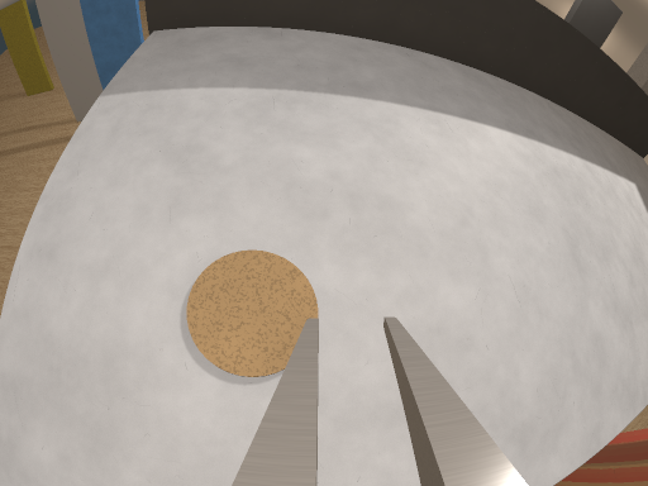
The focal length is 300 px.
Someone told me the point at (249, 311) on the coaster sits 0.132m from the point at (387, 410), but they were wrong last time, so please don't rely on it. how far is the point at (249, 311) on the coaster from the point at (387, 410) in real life I'd say 0.122m.
